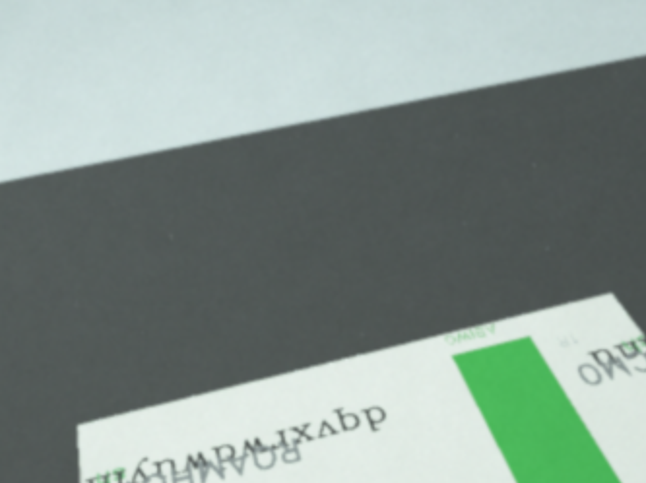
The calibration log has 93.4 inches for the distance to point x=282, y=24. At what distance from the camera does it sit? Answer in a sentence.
The depth of point x=282, y=24 is 93.4 inches.
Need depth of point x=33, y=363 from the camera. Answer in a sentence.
The depth of point x=33, y=363 is 14.6 inches.
